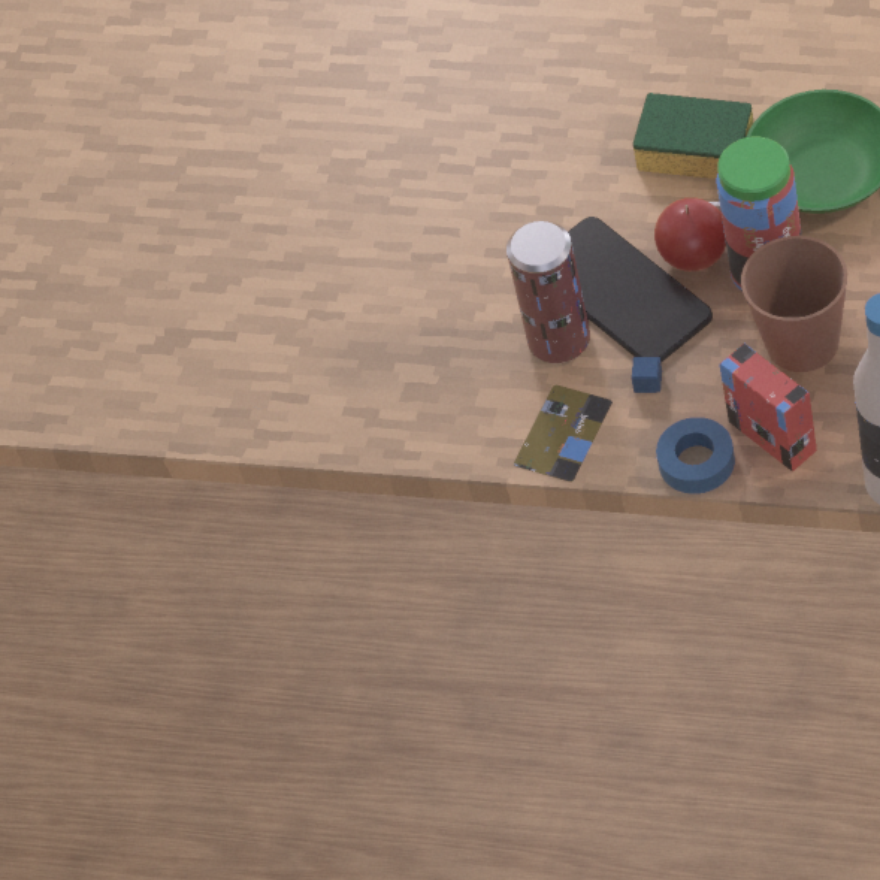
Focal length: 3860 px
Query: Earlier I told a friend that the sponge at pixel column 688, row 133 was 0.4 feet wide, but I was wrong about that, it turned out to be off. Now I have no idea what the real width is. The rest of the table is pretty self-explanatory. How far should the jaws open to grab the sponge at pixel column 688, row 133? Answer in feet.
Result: Around 0.3 feet across.
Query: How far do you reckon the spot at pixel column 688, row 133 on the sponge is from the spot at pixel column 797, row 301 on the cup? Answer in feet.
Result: It's about 0.6 feet.
